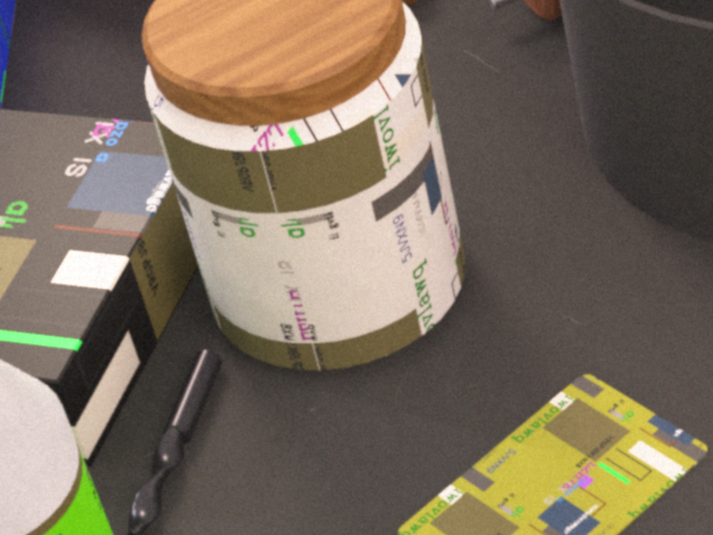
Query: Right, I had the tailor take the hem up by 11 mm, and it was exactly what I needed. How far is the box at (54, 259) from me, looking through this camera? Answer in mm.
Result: 751 mm
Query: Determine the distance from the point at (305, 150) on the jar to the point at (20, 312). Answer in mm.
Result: 119 mm
